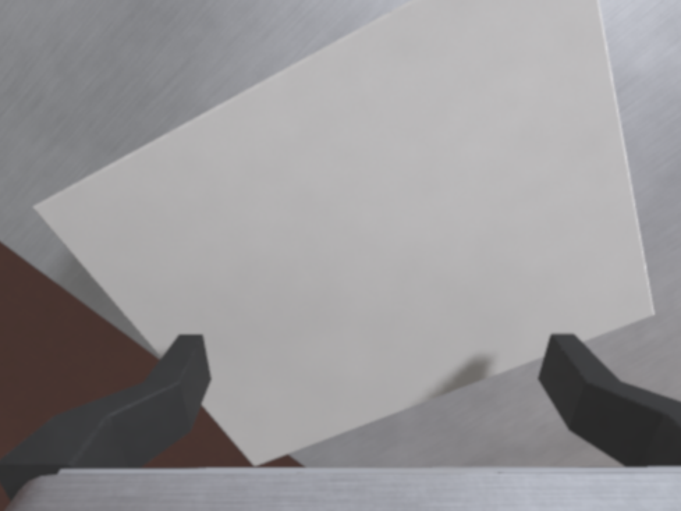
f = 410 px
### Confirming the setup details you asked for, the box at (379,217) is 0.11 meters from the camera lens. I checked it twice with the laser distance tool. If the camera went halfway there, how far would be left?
0.055 meters

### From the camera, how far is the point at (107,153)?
about 0.186 meters

